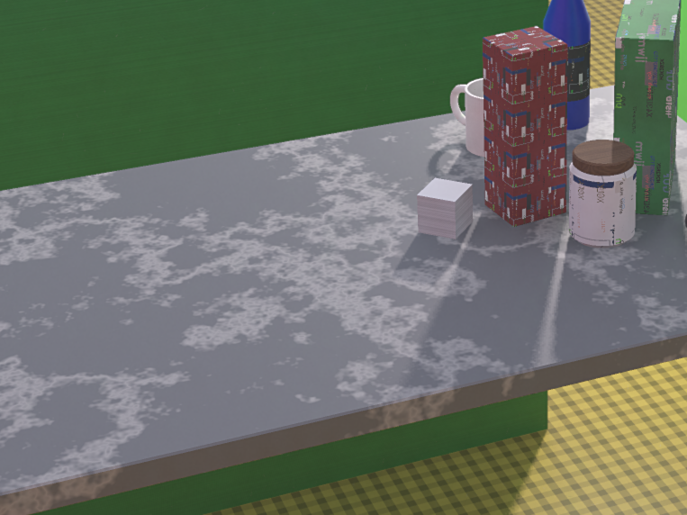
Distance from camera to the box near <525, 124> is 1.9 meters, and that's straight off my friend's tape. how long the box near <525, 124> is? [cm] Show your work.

Distance from the camera = 190.0 cm (as stated)
Edge pixels: (524, 29), (524, 223)
Apparent size = 223 - 29 = 194 px
Focal length ≈ 1750 px
True size = distance from the camera × apparent size / focal length = 190.0 × 194 / 1750 = 21.1 cm
